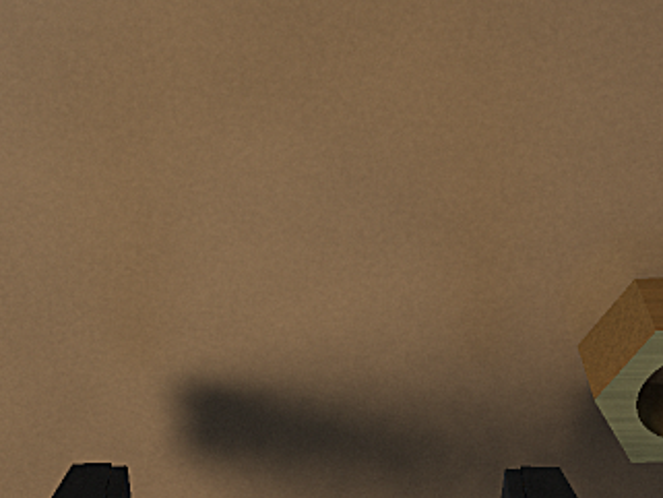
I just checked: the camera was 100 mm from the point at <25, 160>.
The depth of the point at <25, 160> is 100 mm.
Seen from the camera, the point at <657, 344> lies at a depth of 102 mm.
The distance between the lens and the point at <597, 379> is 106 mm.
